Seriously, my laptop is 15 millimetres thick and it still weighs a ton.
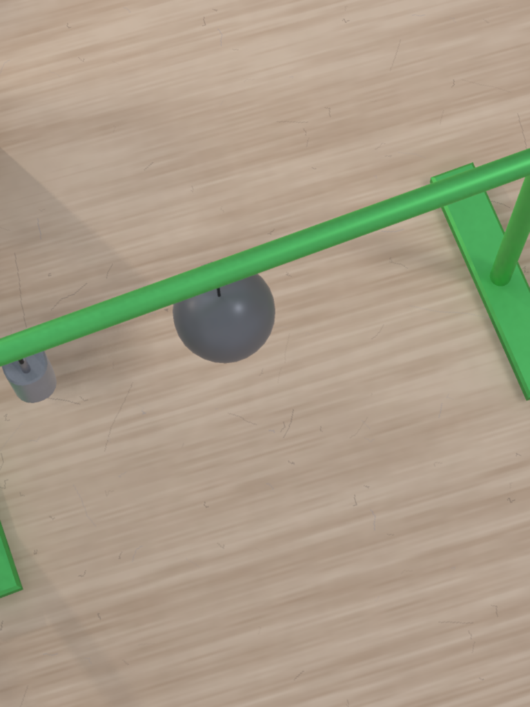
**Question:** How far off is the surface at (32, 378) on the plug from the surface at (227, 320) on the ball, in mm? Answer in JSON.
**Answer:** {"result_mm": 109}

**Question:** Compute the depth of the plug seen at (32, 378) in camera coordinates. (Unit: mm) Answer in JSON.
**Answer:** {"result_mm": 836}

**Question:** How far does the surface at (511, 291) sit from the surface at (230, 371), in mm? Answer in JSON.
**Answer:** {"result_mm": 187}

